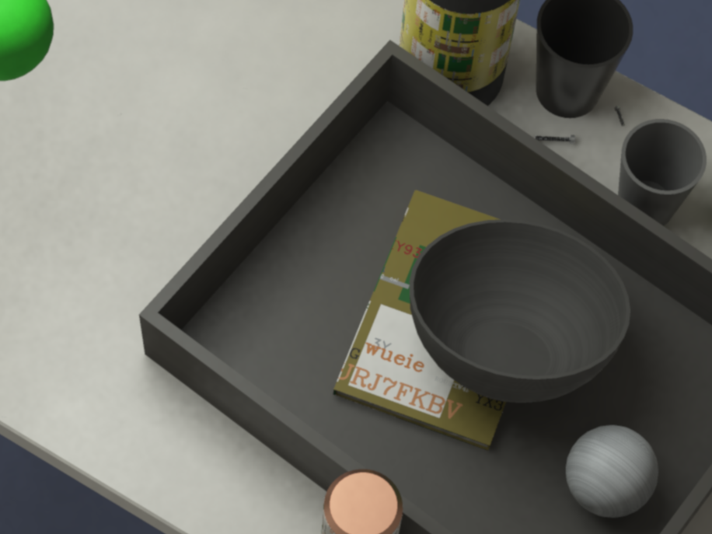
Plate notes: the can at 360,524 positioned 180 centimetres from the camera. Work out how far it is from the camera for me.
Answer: 180 centimetres.
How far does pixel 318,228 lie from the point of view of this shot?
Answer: 213 centimetres.
